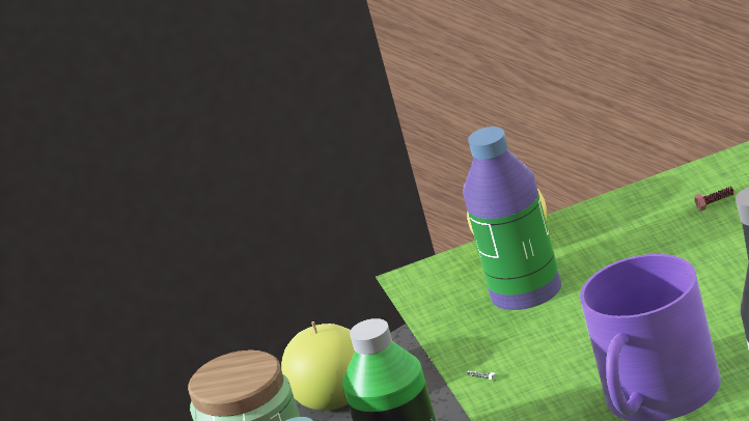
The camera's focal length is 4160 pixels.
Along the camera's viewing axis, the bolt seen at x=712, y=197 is 3.48 meters out.
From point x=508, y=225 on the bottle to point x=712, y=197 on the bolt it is 0.21 meters.
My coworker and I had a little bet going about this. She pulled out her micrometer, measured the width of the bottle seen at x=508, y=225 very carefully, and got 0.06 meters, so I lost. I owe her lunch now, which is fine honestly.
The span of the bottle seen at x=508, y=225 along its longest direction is 0.16 meters.
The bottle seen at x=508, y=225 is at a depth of 3.47 meters.
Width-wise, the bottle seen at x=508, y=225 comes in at 0.06 meters.
